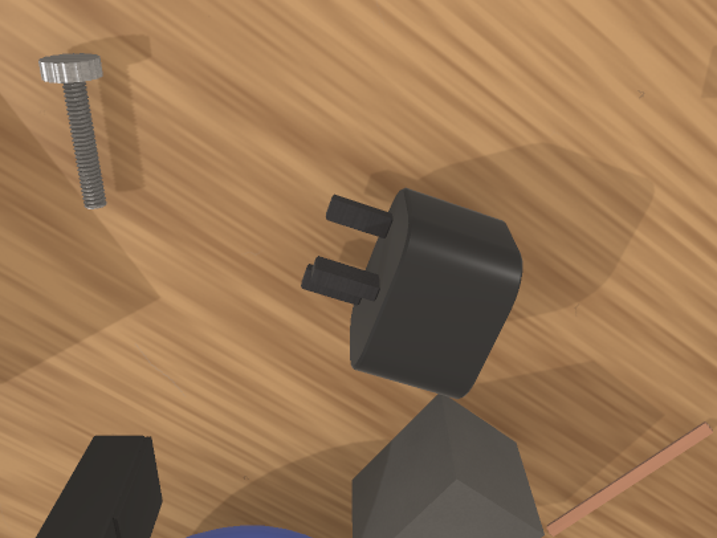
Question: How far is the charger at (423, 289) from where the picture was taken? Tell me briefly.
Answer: The camera is 18 cm from the charger at (423, 289).

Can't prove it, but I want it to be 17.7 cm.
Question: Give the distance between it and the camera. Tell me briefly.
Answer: Looks like 18 cm.

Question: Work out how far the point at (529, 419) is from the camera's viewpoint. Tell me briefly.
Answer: Estimated at 24.8 cm.

